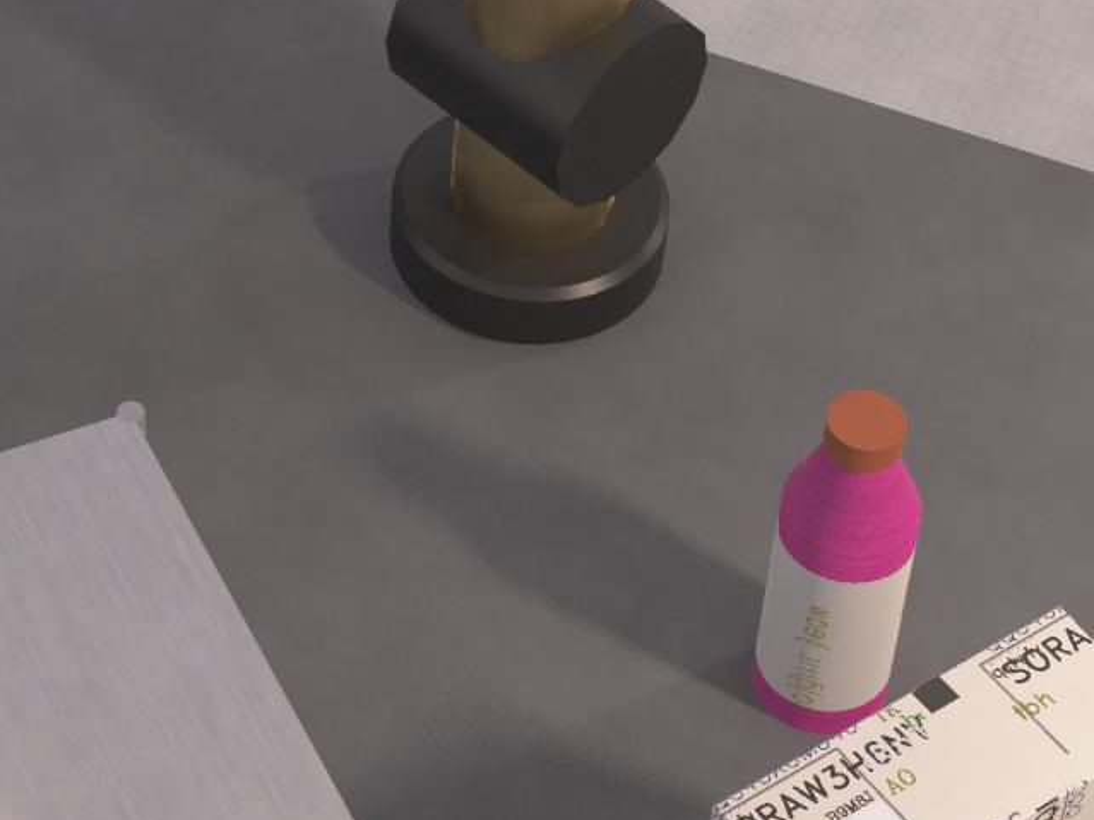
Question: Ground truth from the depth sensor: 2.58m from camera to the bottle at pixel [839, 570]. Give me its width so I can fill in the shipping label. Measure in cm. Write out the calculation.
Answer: Depth = 258.0 cm (as stated)
Opposite edges: (773, 548), (907, 574)
Size in pixels = sqrt((907 - 773)^2 + (574 - 548)^2) = 136 px
Focal length ≈ 4910 px
Physical size = depth * size in pixels / focal length = 258.0 * 136 / 4910 = 7.1 cm
